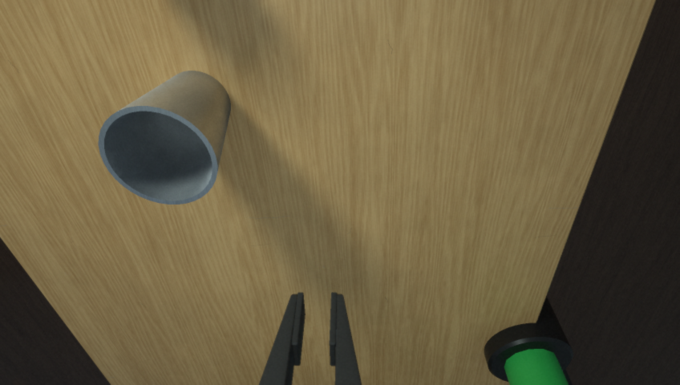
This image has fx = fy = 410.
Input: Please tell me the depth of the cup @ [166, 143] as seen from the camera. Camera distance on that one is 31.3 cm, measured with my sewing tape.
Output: 31.3 cm
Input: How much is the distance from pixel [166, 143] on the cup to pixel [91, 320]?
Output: 32.2 cm
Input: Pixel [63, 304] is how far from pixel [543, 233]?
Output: 54 cm
